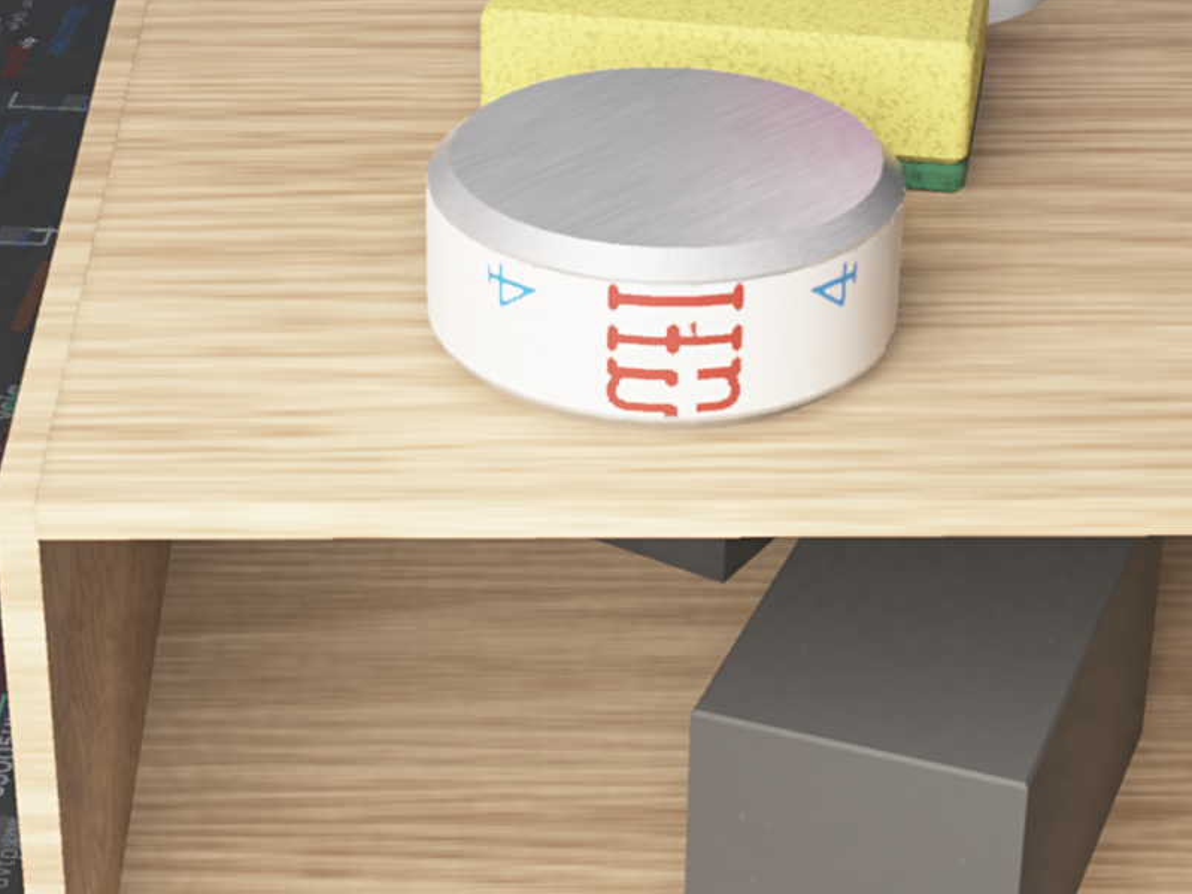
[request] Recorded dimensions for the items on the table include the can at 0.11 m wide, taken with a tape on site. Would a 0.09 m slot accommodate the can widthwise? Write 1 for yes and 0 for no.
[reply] 0
